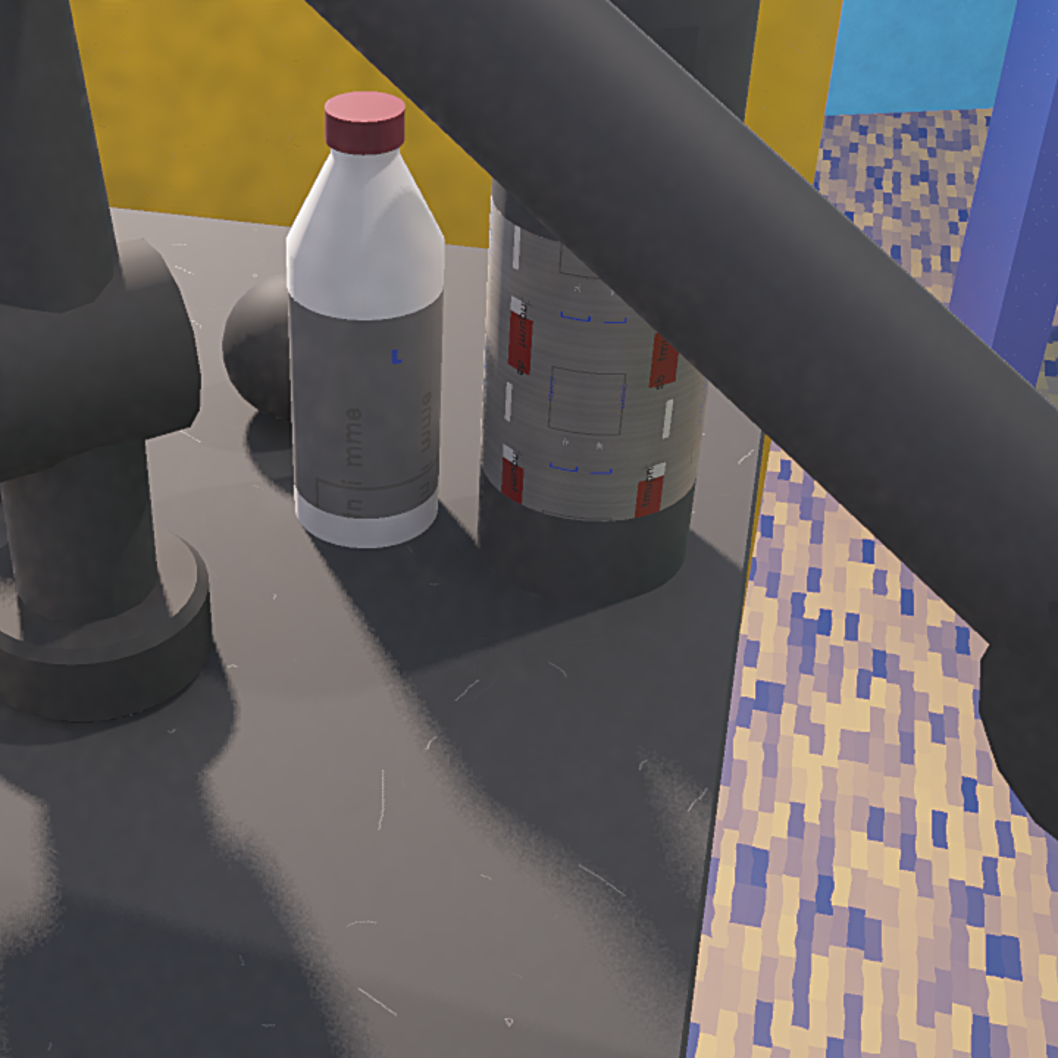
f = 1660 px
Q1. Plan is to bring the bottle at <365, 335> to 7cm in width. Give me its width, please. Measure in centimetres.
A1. 6 cm, roughly.

